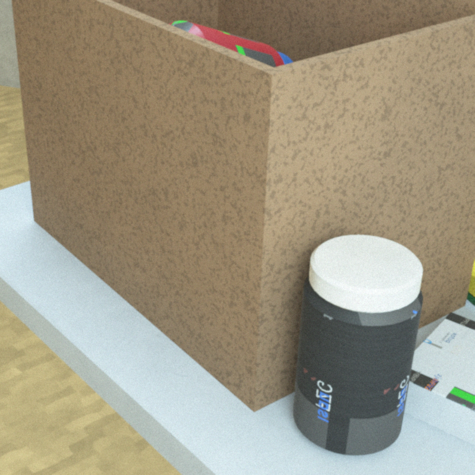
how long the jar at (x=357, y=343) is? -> About 12.7 centimetres.
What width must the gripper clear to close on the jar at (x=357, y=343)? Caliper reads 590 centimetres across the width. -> I think there's been a mix-up: it looks like 6.2 centimetres, not 590 centimetres.
